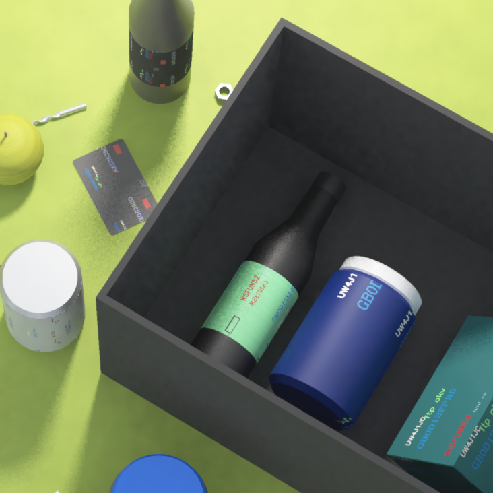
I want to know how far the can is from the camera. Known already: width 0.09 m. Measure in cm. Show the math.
True size ≈ 9.0 cm (as stated)
Edges: (3, 303), (82, 287)
Size in the image = sqrt((82 - 3)^2 + (303 - 287)^2) = 81 px
Focal length ≈ 1940 px
Distance from the camera = focal length * true size / size in the image = 1940 * 9.0 / 81 = 215.6 cm
